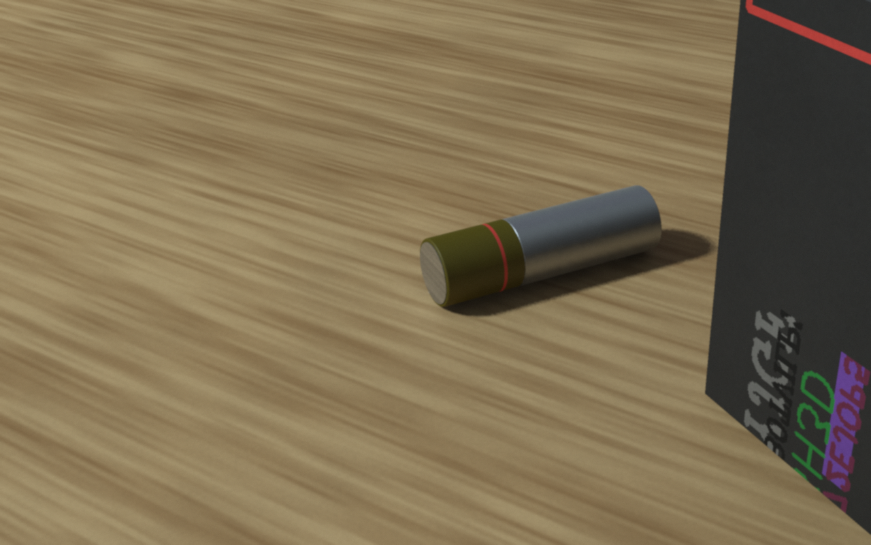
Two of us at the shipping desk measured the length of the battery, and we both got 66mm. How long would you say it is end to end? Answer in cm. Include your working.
Actual size ≈ 6.6 cm (given)
So the length is 6.6 cm.
